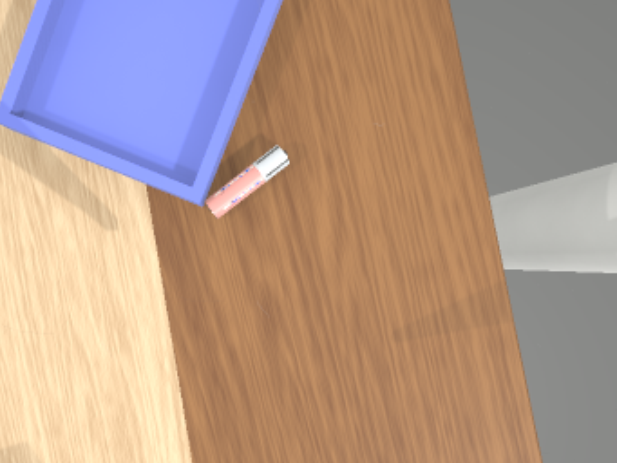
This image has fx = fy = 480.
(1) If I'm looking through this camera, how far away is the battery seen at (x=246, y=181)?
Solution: The camera is 0.23 m from the battery seen at (x=246, y=181).
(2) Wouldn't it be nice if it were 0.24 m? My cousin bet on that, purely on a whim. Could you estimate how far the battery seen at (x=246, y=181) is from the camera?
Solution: About 0.23 m from the camera.
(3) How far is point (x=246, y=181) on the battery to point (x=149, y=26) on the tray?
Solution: Just about 0.09 m.
